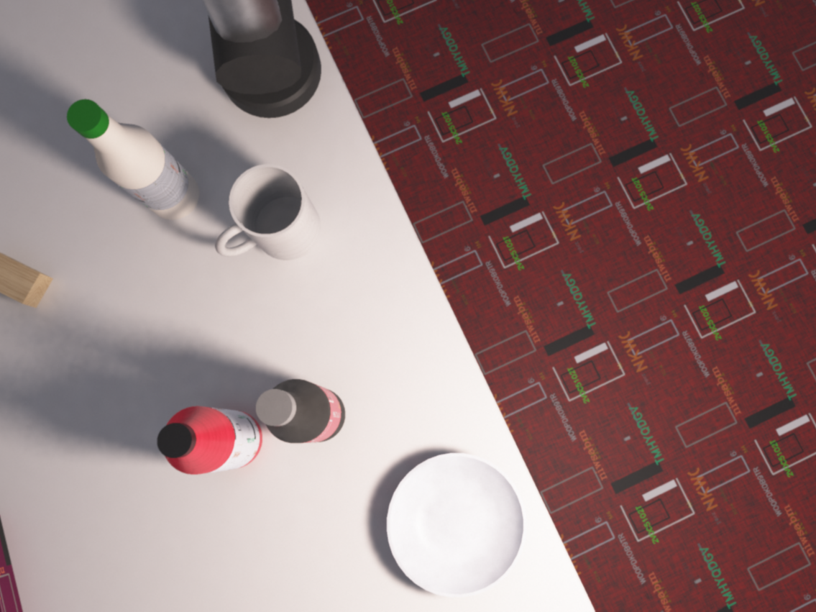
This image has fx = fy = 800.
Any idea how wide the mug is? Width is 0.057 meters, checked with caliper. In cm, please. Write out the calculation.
Physical size = 5.7 cm (as stated)
So the width is 5.7 cm.
